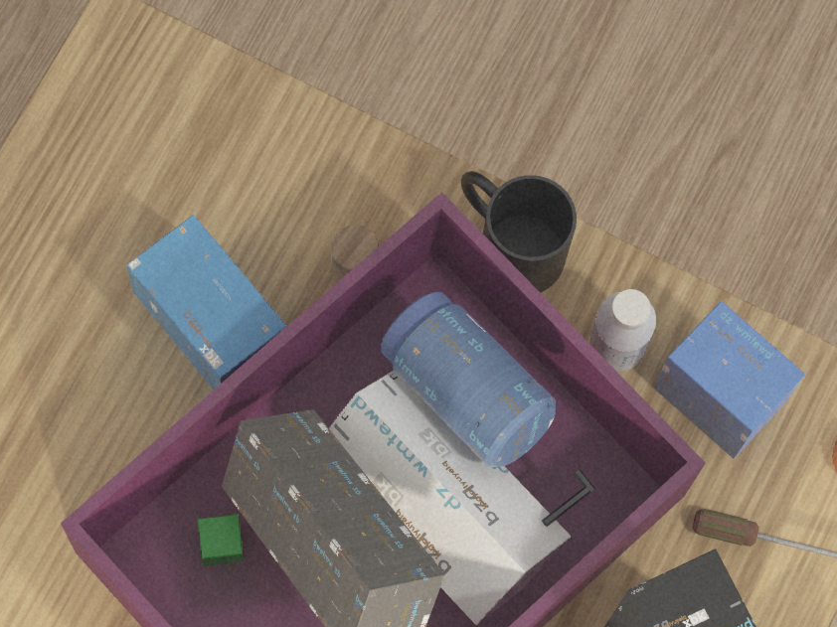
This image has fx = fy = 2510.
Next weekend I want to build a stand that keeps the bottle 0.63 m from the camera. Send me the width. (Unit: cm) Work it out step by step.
Distance from the camera ≈ 201.6 cm
Opposite edges: (595, 317), (649, 340)
Span in the image = sqrt((649 - 595)^2 + (340 - 317)^2) = 59 px
True span = distance from the camera * span in the image / focal length = 201.6 * 59 / 2510 = 4.7 cm
